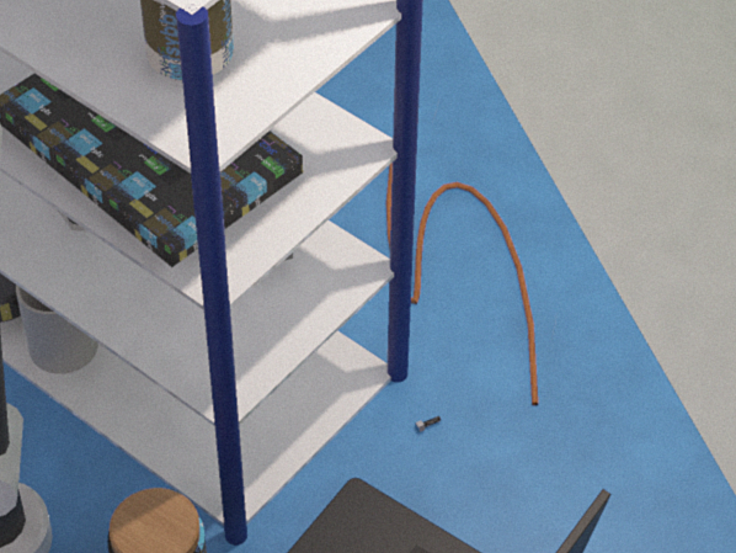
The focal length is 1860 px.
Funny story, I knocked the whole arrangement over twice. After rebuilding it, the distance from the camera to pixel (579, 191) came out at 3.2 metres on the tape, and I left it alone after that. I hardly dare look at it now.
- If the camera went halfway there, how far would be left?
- Going by the figure you gave, it's 1.6 metres.
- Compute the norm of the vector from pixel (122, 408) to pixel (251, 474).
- It comes to 0.15 metres.
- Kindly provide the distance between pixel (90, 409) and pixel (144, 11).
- It comes to 0.58 metres.
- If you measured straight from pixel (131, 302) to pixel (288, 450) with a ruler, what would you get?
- It comes to 0.23 metres.
